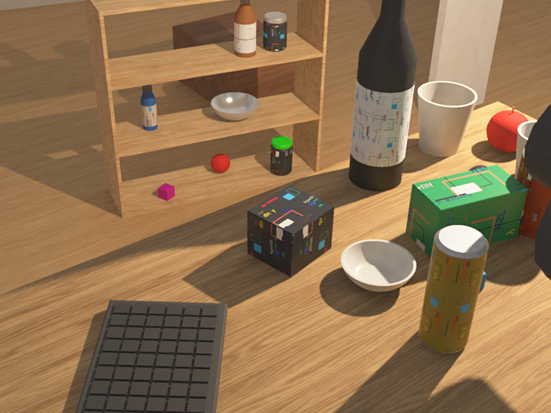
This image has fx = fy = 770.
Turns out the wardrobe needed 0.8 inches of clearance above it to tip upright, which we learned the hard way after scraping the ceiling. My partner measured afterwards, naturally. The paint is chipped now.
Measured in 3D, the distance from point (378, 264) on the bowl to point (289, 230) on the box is 4.9 inches.
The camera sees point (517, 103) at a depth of 120 inches.
